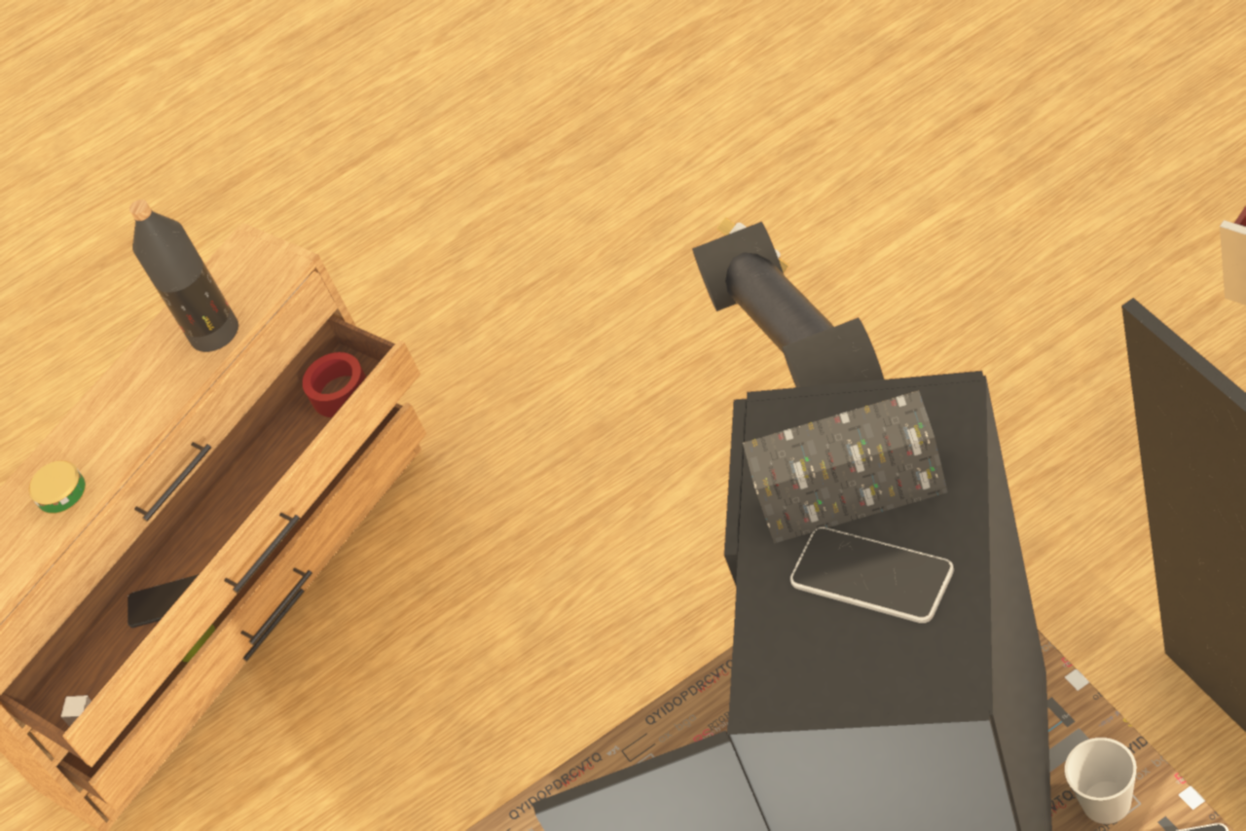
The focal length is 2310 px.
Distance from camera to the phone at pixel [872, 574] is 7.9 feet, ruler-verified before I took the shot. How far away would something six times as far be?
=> That would be 47.4 feet.
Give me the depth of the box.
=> The depth is 7.9 feet.
